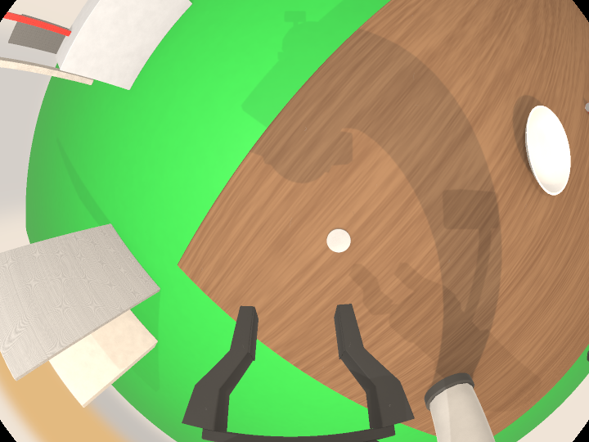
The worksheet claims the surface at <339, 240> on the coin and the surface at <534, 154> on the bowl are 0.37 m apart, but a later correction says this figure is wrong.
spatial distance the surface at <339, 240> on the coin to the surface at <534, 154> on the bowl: 0.29 m
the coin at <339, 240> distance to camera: 0.23 m
